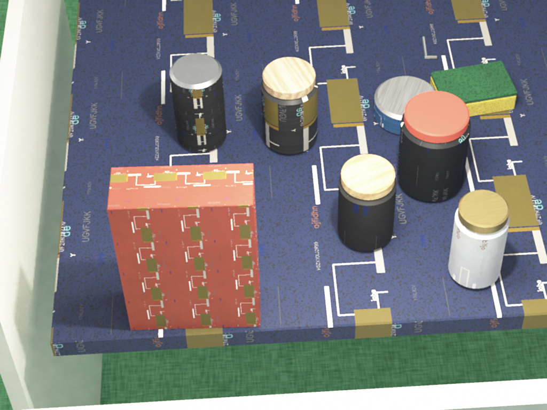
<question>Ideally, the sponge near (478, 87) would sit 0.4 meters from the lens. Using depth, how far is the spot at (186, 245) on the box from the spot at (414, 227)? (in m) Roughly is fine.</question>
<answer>0.3 meters</answer>
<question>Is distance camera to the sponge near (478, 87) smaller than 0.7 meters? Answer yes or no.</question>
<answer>no</answer>
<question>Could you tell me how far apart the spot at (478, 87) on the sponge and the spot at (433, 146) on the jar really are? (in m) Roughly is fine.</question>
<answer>0.2 meters</answer>
